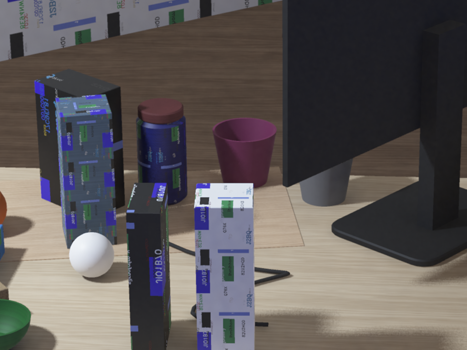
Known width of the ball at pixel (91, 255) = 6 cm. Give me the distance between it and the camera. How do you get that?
True size ≈ 6.0 cm (from the question)
Opposite edges: (76, 270), (107, 239)
Size in pixels = √((107 - 76)² + (270 - 239)²) = 44 px
Focal length ≈ 1840 px
Distance = focal length × true size / size in pixels = 1840 × 6.0 / 44 = 250.9 cm
